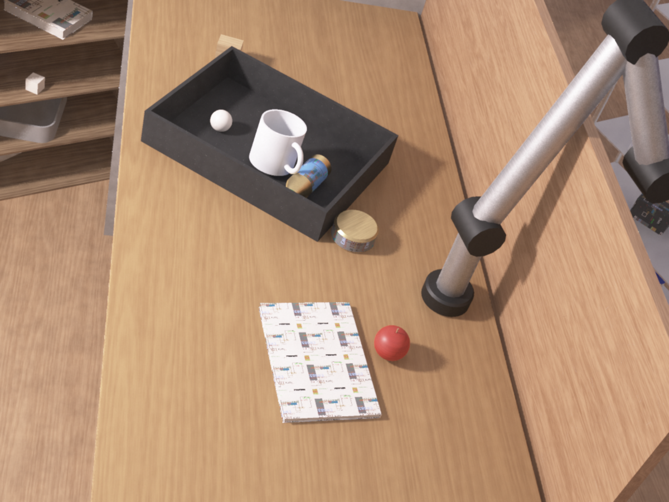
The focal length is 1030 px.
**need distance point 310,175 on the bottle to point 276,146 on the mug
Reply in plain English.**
That's roughly 0.08 m.

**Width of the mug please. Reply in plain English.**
Roughly 0.1 m.

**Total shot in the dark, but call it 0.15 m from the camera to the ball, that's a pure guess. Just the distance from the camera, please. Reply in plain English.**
I'd estimate 2.01 m.

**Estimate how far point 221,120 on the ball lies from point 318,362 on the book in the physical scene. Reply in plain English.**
Straight line: 0.58 m.

